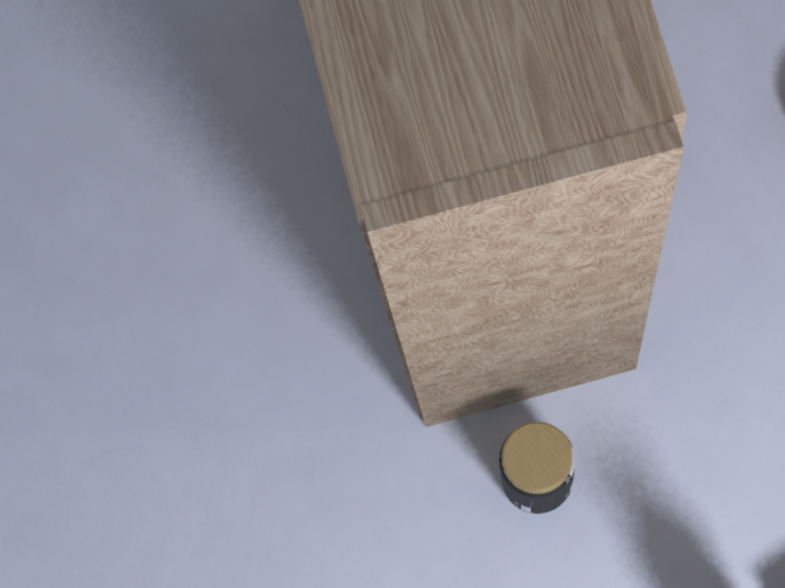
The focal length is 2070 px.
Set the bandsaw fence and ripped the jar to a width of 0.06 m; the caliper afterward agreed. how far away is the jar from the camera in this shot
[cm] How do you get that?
True span = 6.0 cm (your figure)
Edges: (500, 467), (574, 467)
Span in the image = 574 - 500 = 74 px
Distance = focal length * true span / span in the image = 2070 * 6.0 / 74 = 167.8 cm
